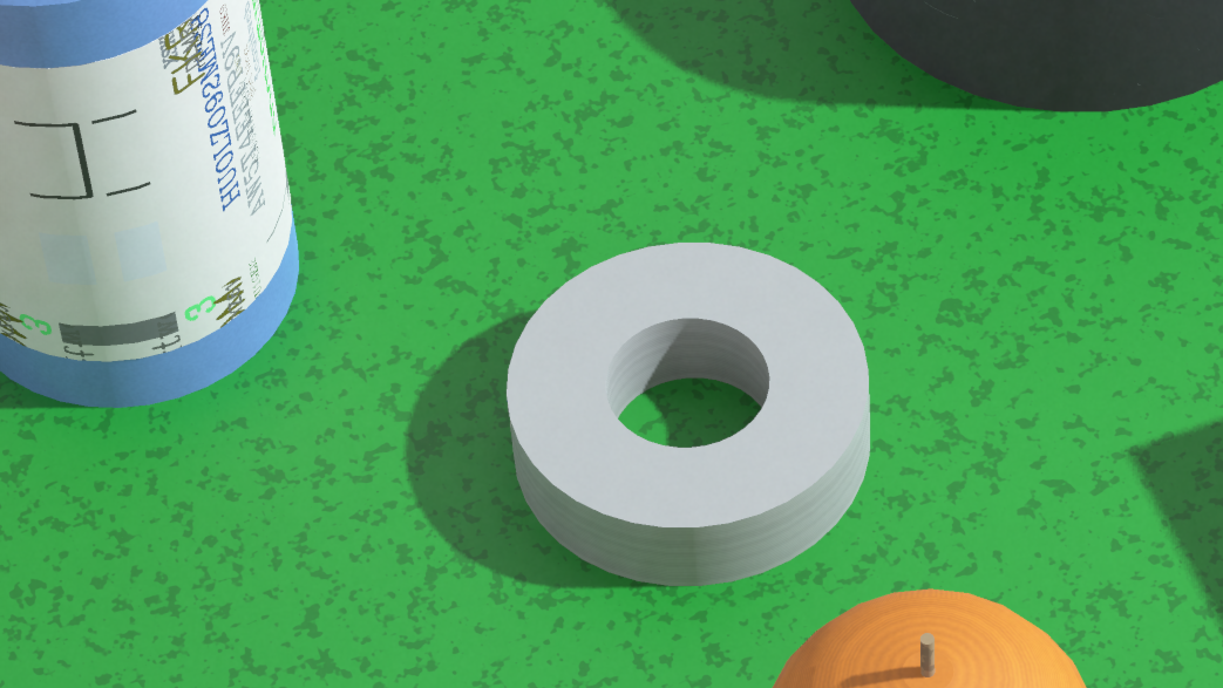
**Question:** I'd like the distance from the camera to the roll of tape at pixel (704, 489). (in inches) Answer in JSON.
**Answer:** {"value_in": 41.3}

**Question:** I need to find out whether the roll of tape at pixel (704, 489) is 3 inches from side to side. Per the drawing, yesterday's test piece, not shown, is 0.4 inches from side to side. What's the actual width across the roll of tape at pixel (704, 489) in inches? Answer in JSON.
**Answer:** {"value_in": 2.7}

